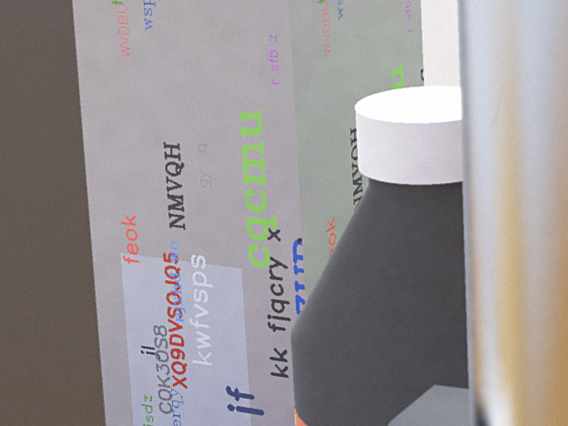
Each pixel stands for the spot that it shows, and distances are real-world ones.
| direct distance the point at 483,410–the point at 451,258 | 17.8 cm. |
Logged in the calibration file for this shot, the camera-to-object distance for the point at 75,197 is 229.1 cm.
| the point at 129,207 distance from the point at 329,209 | 5.4 cm. |
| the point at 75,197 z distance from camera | 229.1 cm. |
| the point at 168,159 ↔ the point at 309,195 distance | 3.9 cm. |
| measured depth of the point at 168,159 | 64.4 cm. |
